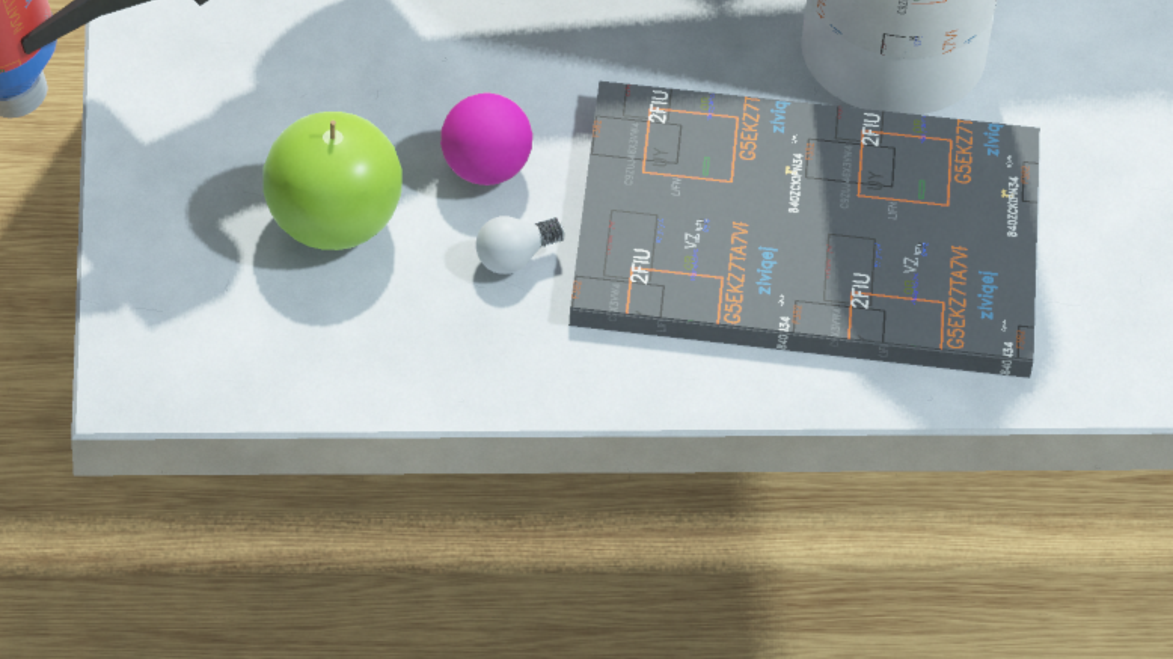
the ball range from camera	1.89 m
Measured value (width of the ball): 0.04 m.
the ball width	0.04 m
